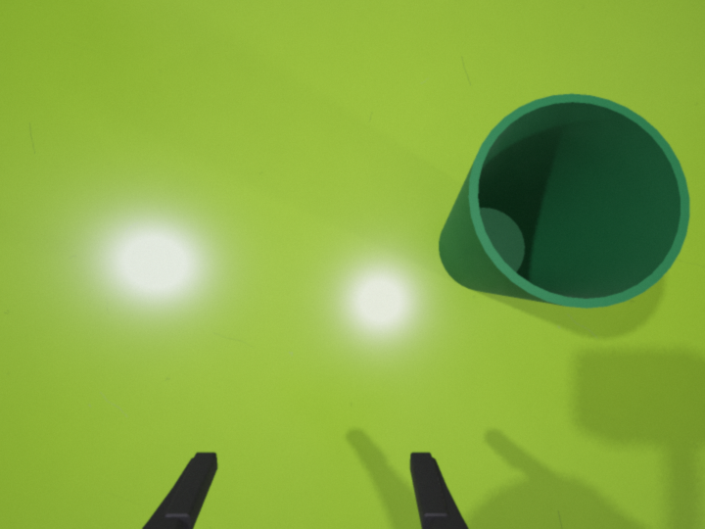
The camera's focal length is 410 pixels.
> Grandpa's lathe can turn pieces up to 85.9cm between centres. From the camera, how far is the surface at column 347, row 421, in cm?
around 21.9 cm
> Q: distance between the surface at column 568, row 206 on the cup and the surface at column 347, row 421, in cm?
around 15.4 cm
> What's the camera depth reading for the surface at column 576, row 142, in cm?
around 15.6 cm
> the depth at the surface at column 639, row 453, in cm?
around 21.6 cm
